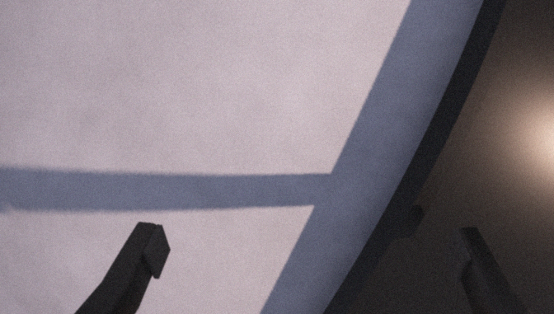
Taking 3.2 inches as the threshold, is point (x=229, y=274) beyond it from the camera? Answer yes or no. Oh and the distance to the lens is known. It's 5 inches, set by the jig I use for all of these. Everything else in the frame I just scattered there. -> Yes
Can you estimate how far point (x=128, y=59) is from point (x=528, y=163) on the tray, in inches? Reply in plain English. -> Measured point to point, point (x=528, y=163) on the tray and point (x=128, y=59) are 5.8 inches apart.
